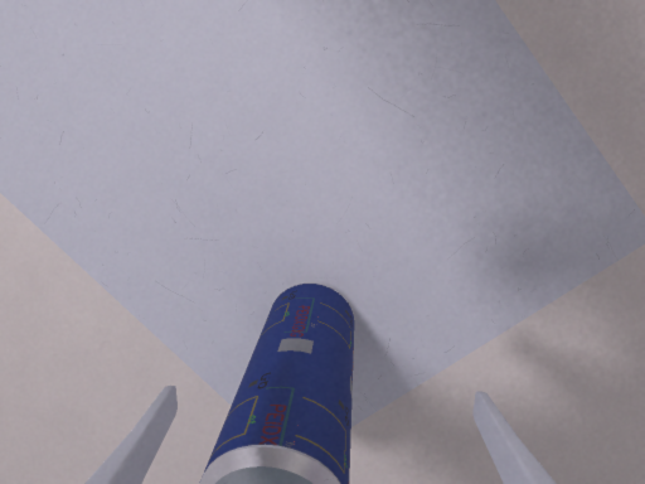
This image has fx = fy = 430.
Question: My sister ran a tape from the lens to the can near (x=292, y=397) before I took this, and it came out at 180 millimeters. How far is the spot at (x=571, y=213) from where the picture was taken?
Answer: 259 millimeters

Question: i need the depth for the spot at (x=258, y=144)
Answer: 261 millimeters

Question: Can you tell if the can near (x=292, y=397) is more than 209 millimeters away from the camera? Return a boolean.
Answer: false

